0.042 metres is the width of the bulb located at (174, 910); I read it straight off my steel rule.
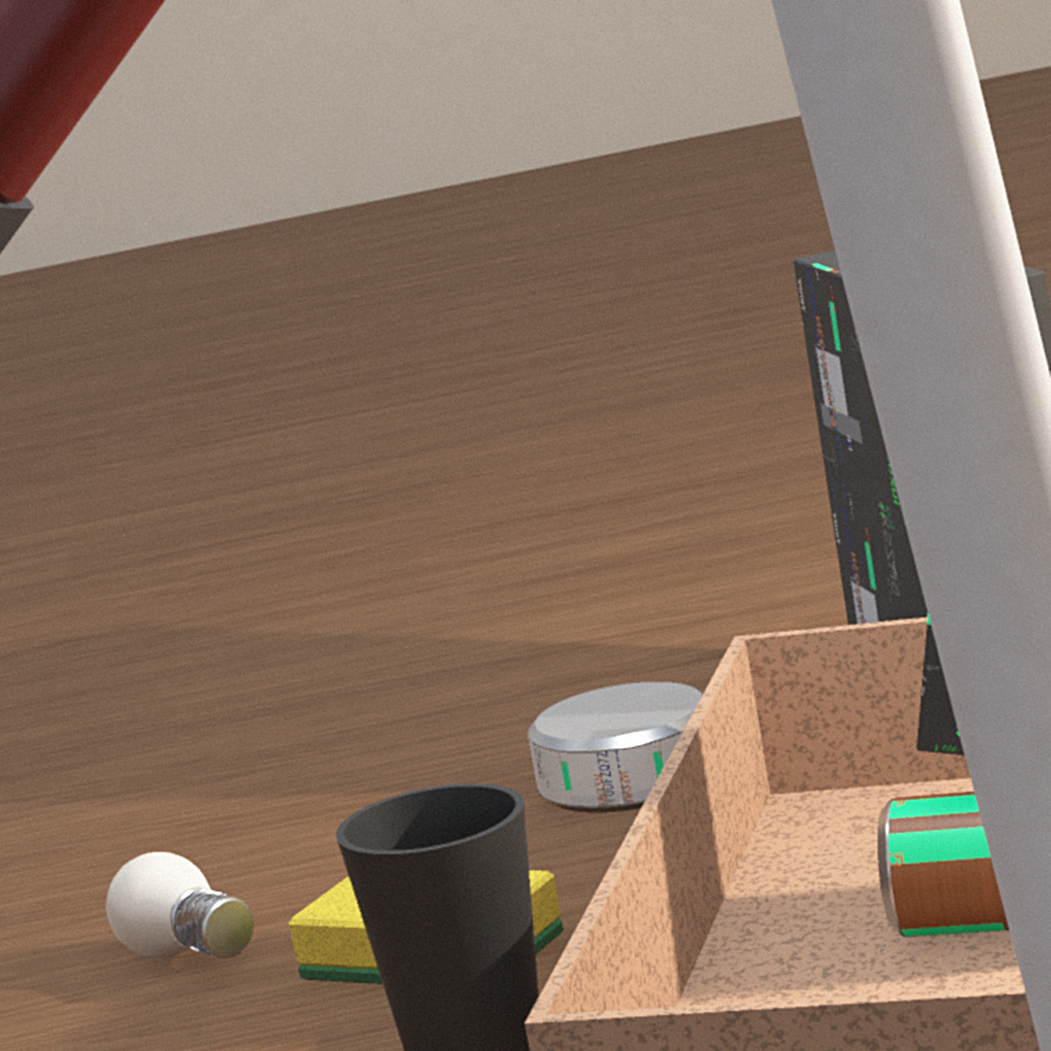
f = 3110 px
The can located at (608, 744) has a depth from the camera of 1.387 metres.
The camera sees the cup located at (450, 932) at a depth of 1.102 metres.
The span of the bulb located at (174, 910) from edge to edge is 0.042 metres.
